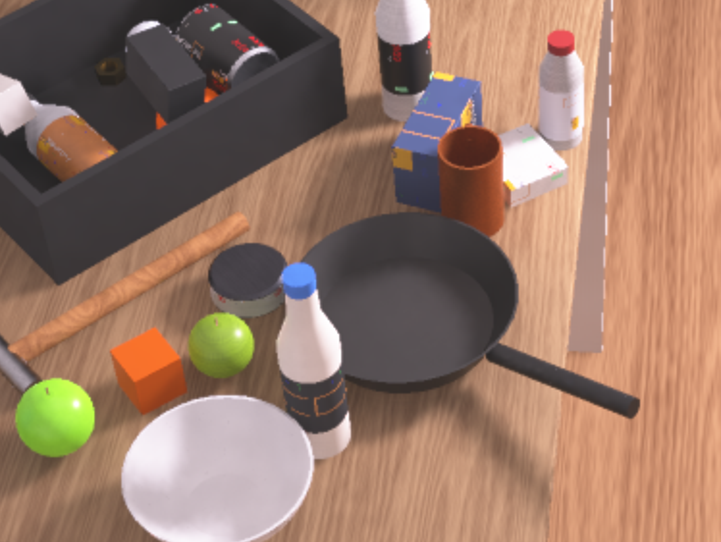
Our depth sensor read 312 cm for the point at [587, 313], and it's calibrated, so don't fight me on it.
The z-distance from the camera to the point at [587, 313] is 312 cm.
